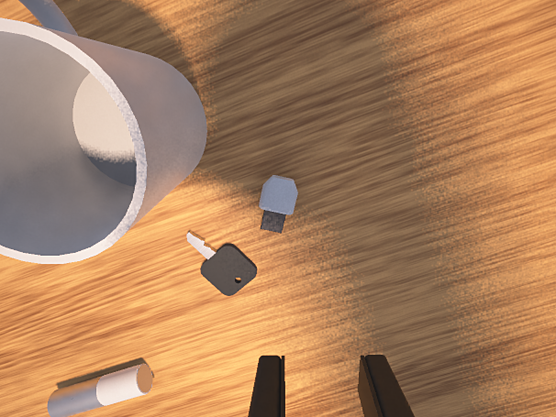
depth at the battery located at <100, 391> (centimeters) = 21.4
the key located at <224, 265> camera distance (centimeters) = 19.8
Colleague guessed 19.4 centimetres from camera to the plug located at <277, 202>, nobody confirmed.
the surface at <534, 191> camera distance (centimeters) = 18.6
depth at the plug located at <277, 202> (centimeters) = 18
